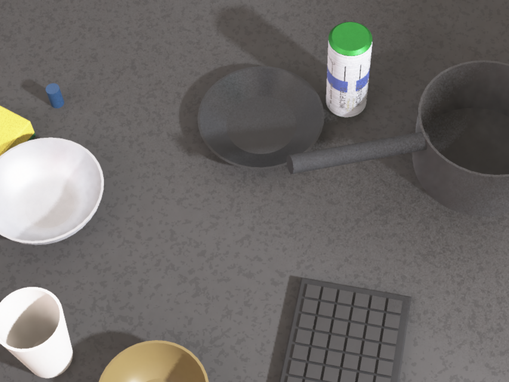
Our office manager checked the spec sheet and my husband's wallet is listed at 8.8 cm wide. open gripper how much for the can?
~5.1 cm
